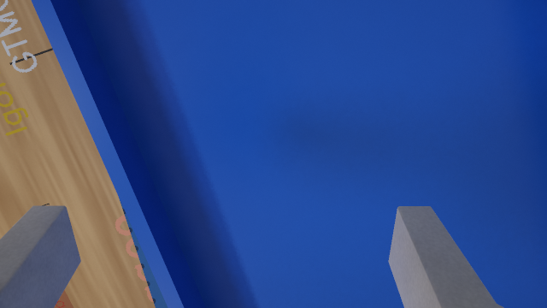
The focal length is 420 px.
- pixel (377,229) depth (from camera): 20.8 centimetres
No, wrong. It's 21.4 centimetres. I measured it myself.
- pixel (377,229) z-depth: 21.4 centimetres
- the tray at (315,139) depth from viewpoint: 20.1 centimetres
